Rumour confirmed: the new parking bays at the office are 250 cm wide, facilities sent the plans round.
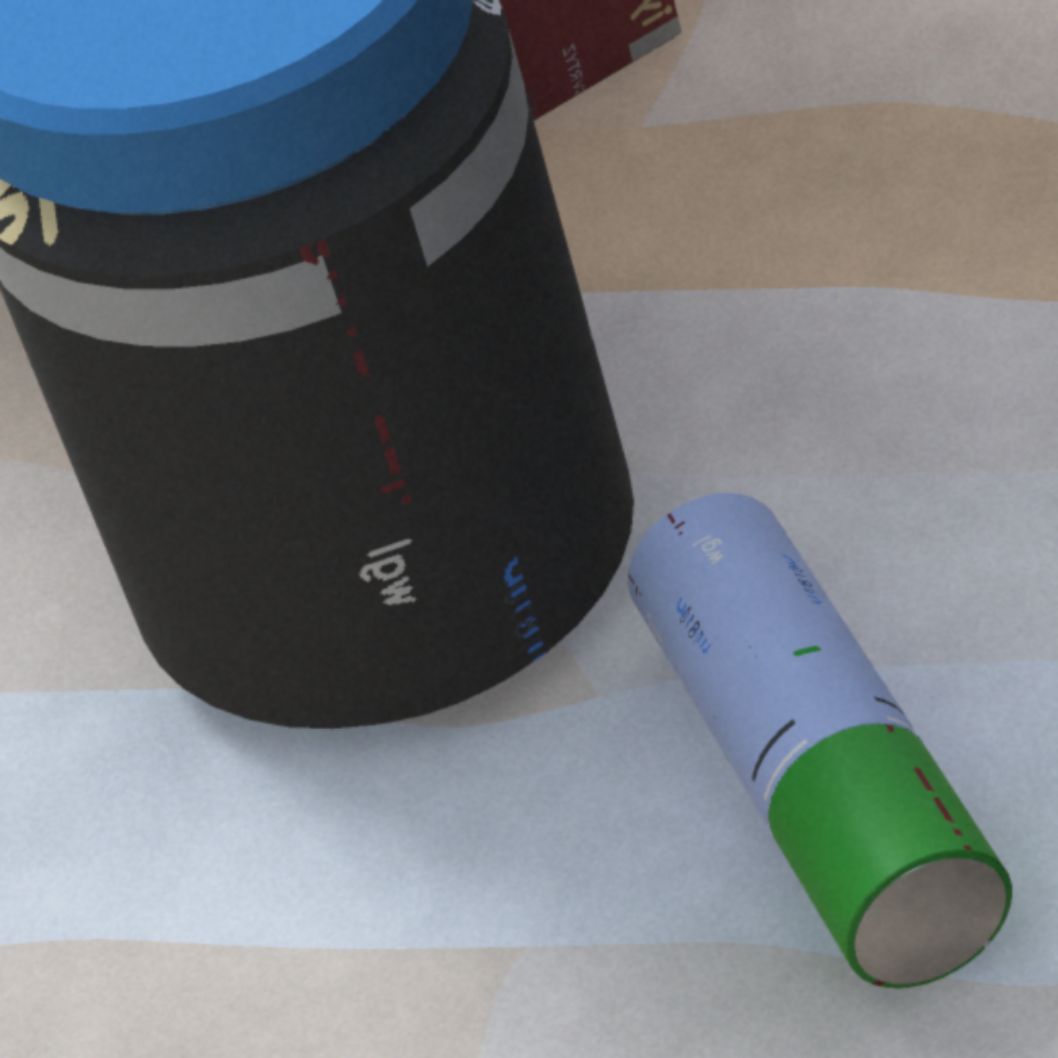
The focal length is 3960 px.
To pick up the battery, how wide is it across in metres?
0.02

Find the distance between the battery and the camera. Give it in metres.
0.461

